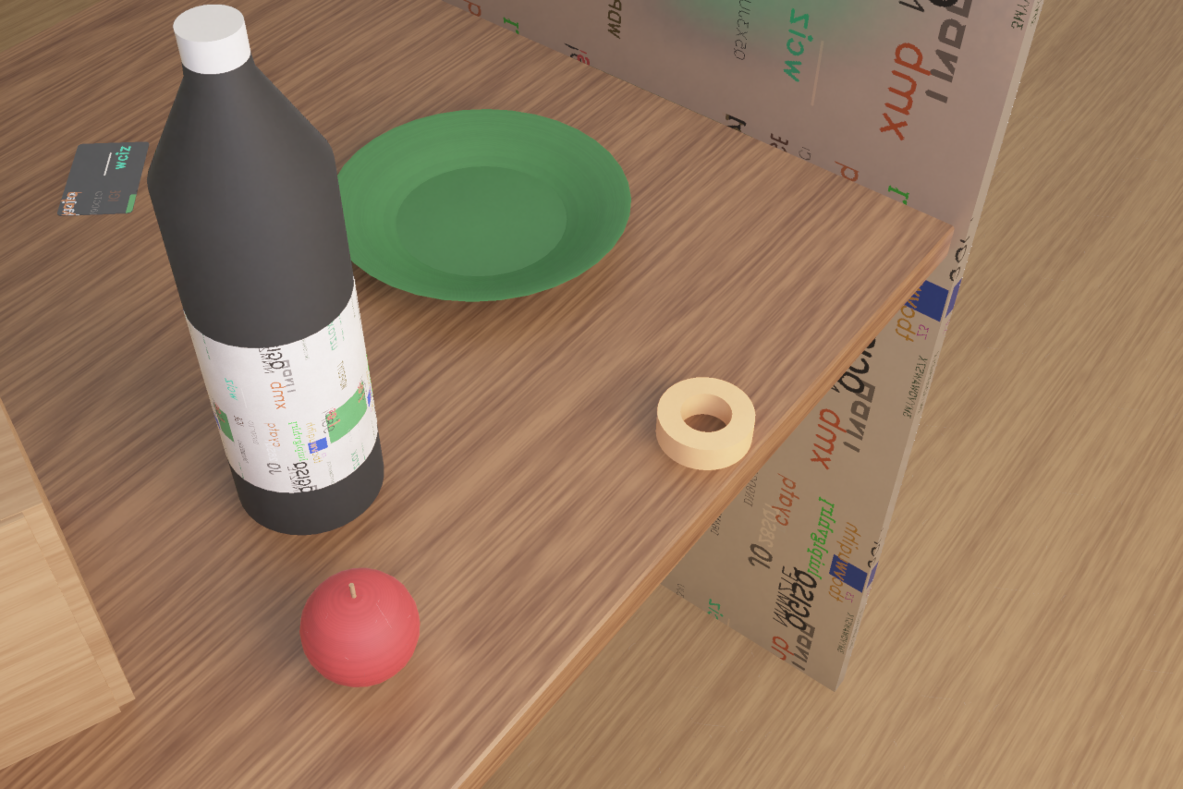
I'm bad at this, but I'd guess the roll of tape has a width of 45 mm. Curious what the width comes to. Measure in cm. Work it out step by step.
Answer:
Distance ≈ 80.9 cm
Endpoints: (657, 417), (752, 429)
Size in the image = √((752 − 657)² + (429 − 417)²) = 96 px
Focal length ≈ 1320 px
True size = distance × size in the image ÷ focal length = 80.9 × 96 ÷ 1320 = 5.9 cm
